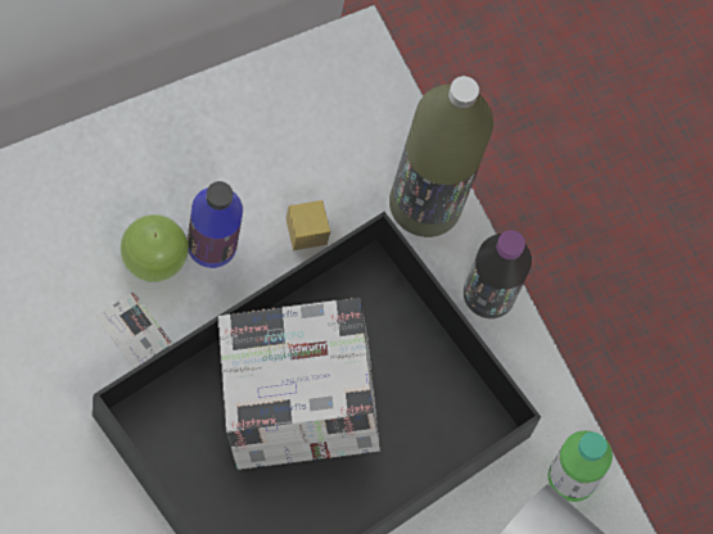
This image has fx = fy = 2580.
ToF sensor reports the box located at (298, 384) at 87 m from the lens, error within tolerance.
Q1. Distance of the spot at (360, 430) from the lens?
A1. 2.81 m.

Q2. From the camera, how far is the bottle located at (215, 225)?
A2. 2.88 m.

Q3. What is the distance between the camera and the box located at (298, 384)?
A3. It looks closer to 2.81 m, so I'd double-check that 87 m.

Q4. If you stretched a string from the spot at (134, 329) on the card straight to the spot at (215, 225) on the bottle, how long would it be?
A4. 0.17 m.

